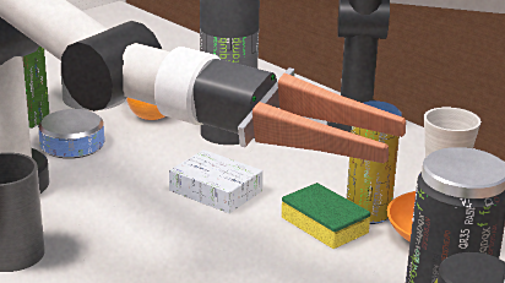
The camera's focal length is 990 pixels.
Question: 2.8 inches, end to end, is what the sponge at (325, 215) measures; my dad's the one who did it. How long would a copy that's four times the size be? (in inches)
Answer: 11.2

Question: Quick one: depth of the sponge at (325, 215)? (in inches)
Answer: 32

